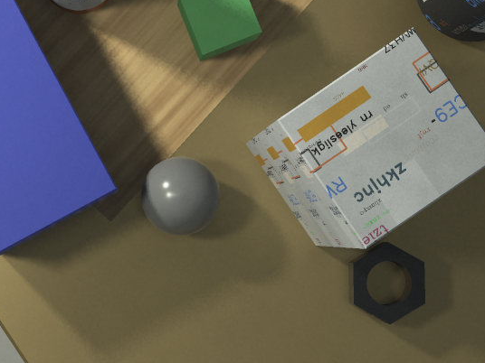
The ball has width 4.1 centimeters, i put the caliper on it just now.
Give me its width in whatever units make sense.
4.1 centimeters

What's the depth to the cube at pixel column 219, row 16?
87.5 centimeters

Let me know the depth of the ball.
86.1 centimeters

